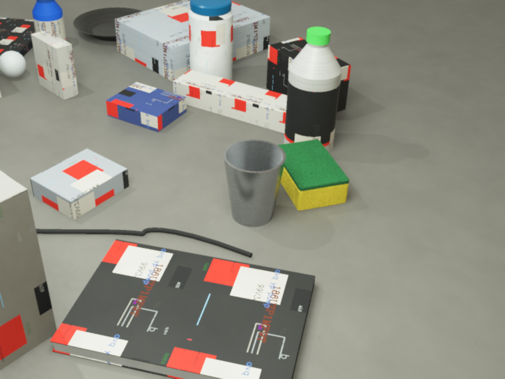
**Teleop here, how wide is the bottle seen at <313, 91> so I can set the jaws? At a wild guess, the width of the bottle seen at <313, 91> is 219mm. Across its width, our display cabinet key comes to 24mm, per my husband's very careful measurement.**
Around 68mm, I'd say.

